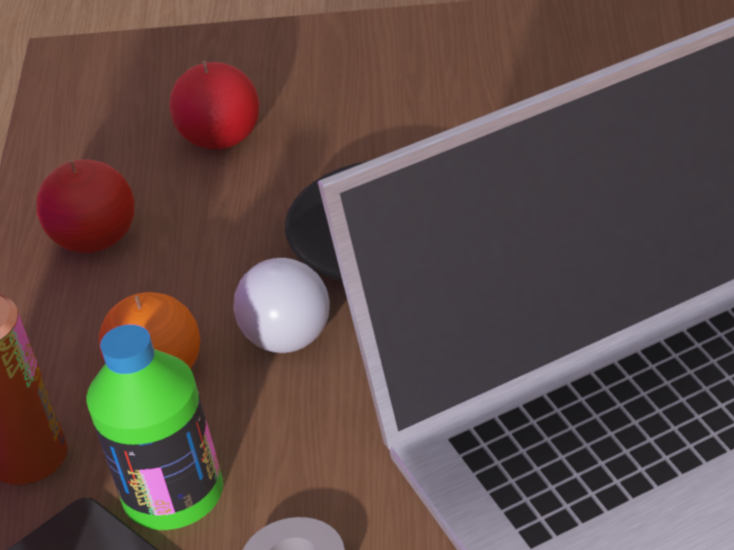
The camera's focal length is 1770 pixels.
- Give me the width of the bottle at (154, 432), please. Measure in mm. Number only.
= 65
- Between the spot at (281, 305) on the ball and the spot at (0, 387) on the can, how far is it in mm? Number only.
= 197
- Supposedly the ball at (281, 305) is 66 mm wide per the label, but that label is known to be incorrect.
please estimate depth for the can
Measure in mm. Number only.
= 1119
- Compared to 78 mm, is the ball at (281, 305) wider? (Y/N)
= N.
